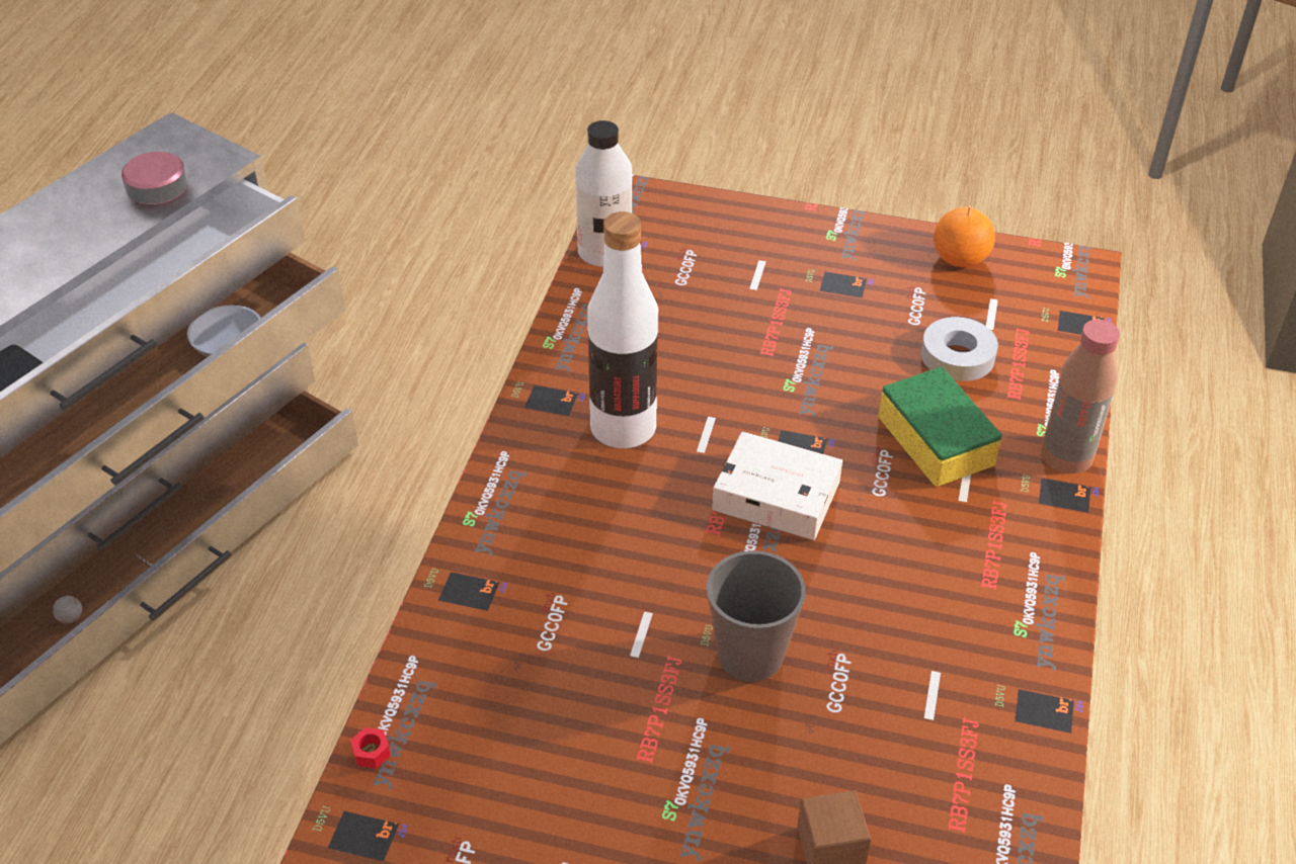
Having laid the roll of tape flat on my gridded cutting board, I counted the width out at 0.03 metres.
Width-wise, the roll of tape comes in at 0.03 metres.
